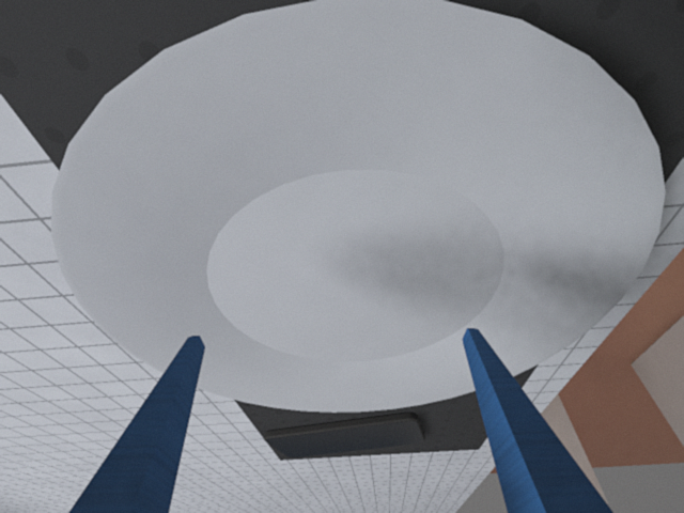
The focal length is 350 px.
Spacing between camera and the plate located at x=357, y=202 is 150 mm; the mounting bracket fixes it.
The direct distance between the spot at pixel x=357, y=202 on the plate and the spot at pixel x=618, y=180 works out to 99 mm.
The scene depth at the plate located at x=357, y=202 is 150 mm.
